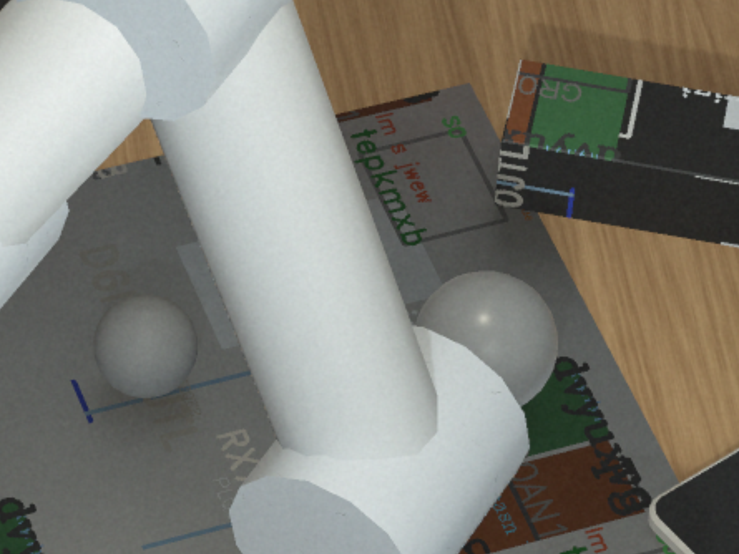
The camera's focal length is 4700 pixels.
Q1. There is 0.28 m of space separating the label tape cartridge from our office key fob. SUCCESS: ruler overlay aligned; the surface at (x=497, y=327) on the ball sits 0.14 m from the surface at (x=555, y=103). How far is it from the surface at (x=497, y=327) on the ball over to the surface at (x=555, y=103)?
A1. The vector from the surface at (x=497, y=327) on the ball to the surface at (x=555, y=103) has a length of 0.14 m.

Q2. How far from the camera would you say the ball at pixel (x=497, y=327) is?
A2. The ball at pixel (x=497, y=327) sits 1.86 m from the camera.

